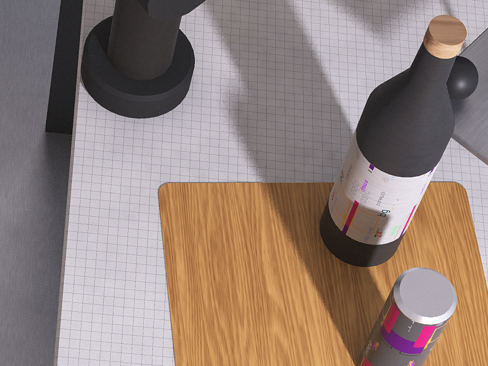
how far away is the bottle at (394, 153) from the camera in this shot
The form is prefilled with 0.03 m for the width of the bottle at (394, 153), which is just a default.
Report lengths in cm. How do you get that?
True size ≈ 7.4 cm
Endpoints: (359, 121), (440, 158)
Size in the image = √((440 − 359)² + (158 − 121)²) = 89 px
Focal length ≈ 1680 px
Distance = focal length × true size ÷ size in the image = 1680 × 7.4 ÷ 89 = 139.7 cm
